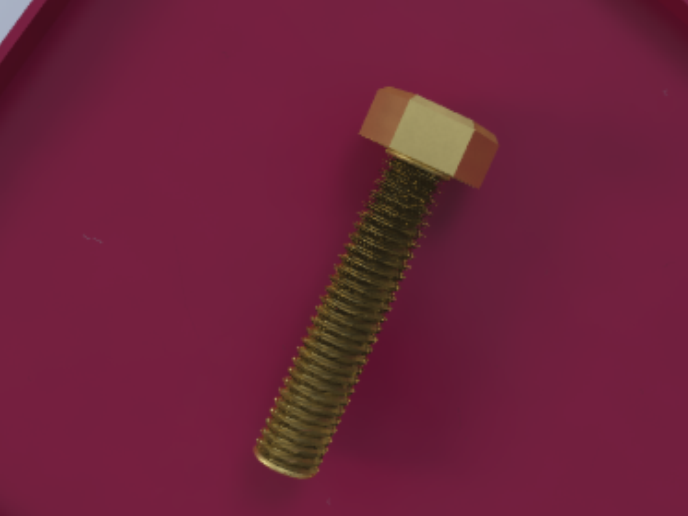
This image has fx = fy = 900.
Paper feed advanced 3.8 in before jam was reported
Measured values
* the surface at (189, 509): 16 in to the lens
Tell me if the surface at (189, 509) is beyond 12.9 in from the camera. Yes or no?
Yes.
